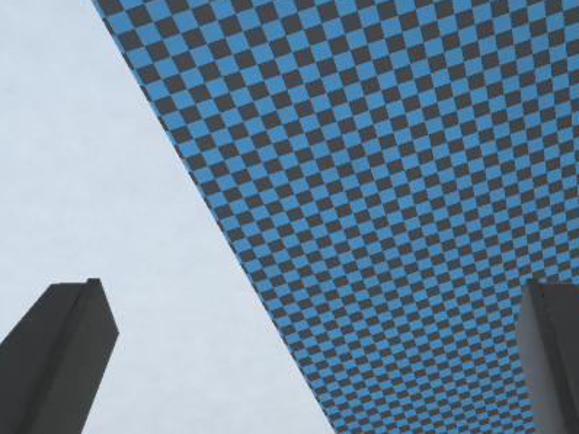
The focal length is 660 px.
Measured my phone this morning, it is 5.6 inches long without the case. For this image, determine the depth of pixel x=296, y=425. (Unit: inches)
86.4 inches.

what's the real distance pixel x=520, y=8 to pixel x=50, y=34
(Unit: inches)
43.4 inches.

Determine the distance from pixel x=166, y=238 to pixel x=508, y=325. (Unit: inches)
45.4 inches.

